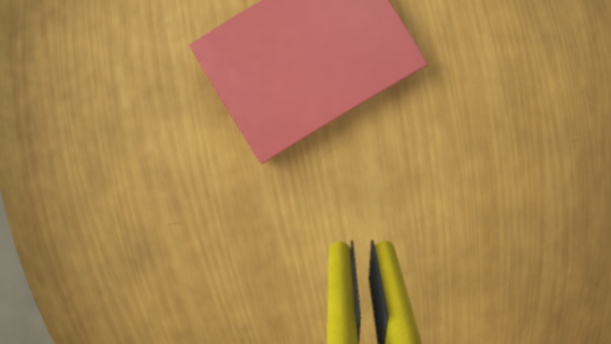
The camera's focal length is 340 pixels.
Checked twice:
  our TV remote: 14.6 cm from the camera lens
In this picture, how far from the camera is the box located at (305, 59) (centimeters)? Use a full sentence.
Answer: The depth at the box located at (305, 59) is 22.1 cm.
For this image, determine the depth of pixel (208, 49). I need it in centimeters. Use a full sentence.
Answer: In camera coordinates, pixel (208, 49) has a depth of 21.8 cm.
